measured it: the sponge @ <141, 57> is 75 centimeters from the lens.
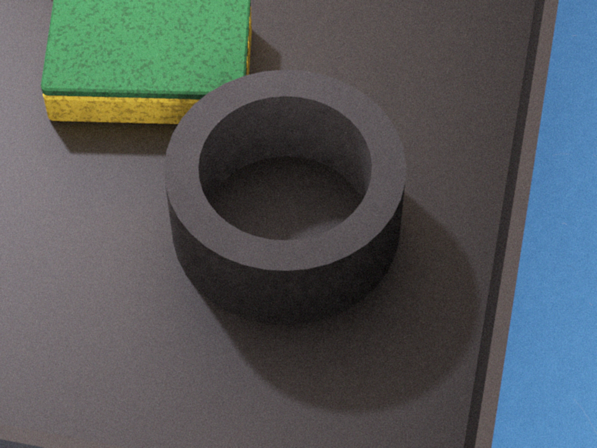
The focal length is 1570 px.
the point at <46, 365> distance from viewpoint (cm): 69.4
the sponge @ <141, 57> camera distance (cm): 75
